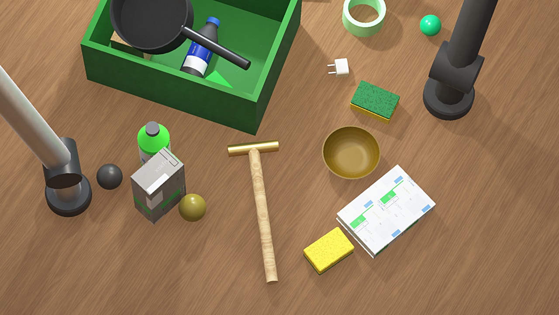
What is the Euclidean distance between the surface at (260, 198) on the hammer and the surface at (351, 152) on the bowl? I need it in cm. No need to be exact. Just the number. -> 23
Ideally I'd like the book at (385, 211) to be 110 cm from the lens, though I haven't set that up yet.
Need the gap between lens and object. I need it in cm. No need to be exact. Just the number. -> 337
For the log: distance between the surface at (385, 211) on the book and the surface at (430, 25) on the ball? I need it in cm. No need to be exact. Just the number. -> 46
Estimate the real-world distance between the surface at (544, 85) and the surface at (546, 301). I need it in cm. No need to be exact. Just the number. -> 51
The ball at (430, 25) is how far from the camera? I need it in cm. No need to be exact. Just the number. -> 353
